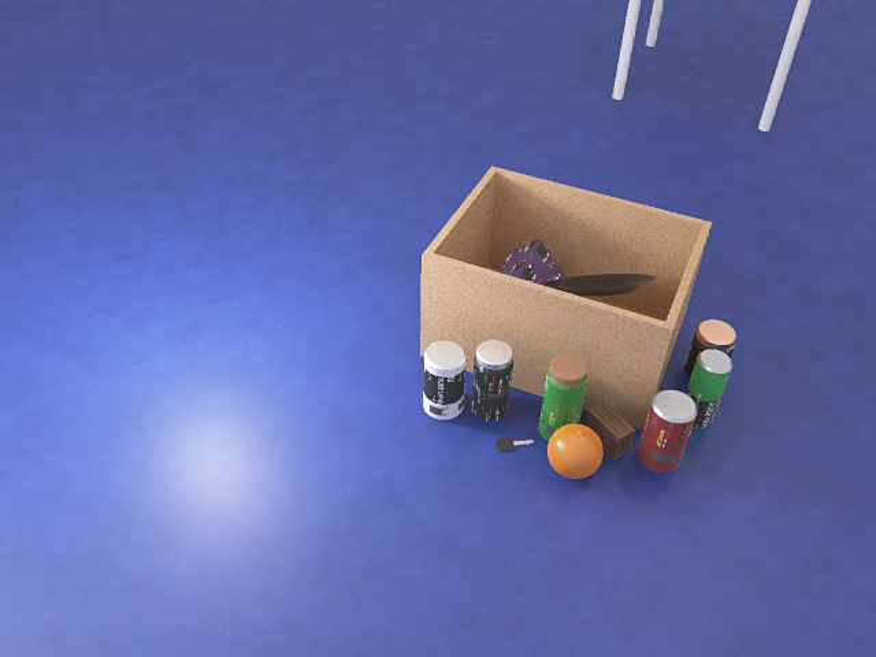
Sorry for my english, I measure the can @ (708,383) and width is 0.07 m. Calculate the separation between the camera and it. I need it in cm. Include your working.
Real size = 7.0 cm (given)
Edge pixels: (688, 383), (722, 394)
Size in pixels = √((722 − 688)² + (394 − 383)²) = 36 px
Focal length ≈ 820 px
Distance from the camera = focal length × real size ÷ size in pixels = 820 × 7.0 ÷ 36 = 159.4 cm
